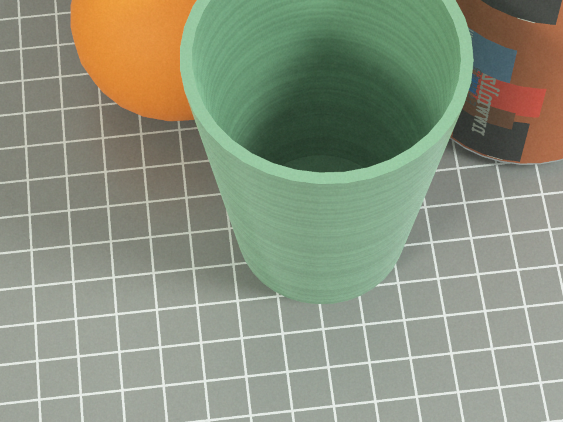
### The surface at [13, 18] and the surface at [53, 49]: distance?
I get 0.7 inches.

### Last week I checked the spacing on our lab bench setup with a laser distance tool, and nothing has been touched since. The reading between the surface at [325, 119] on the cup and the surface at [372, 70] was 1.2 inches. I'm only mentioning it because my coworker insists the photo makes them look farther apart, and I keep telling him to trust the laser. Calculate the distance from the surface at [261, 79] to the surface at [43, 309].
It comes to 3.6 inches.

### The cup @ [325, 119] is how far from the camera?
The camera is 18.2 inches from the cup @ [325, 119].

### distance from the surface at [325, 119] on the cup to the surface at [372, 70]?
Using the given value, 1.2 inches.

